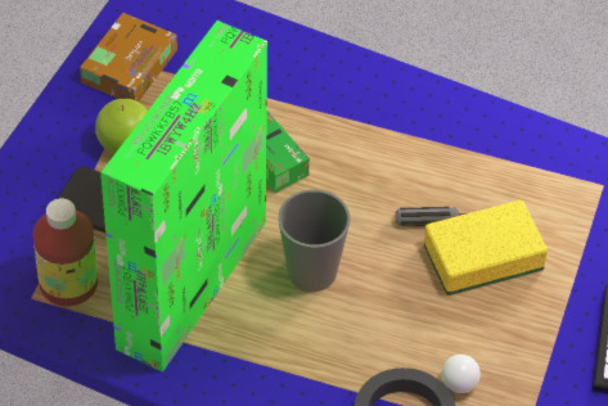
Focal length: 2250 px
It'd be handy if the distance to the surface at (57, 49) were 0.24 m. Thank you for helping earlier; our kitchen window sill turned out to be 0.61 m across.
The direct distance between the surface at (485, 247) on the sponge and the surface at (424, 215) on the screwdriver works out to 0.08 m.
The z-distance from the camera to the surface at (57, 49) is 3.7 m.
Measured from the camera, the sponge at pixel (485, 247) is 2.42 m away.
